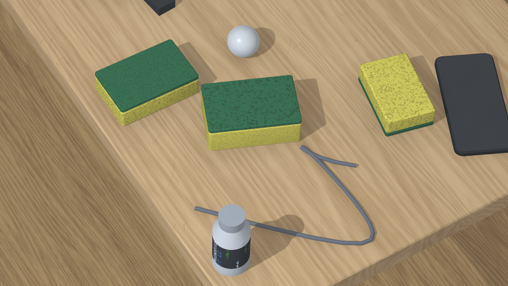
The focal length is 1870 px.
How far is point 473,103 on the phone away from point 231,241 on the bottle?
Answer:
39 cm.
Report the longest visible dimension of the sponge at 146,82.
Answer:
11 cm.
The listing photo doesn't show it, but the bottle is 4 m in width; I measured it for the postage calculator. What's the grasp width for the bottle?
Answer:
About 4 cm, going by the photo. Is 4 m a typo?
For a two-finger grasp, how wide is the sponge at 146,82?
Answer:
8 cm.
